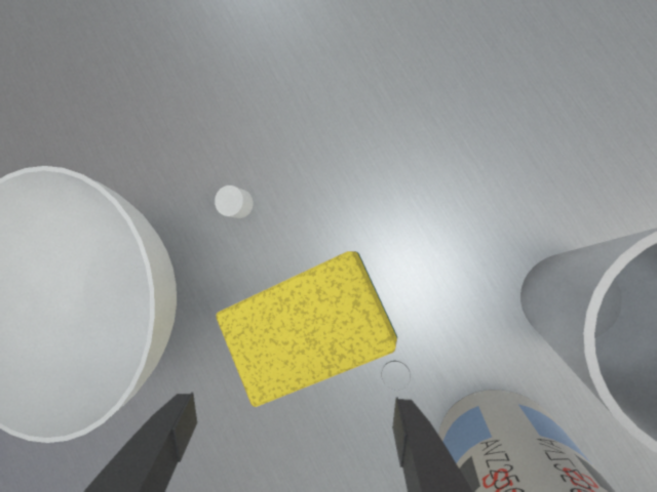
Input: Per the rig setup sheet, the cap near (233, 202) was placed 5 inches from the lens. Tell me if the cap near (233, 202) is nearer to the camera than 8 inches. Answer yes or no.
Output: yes
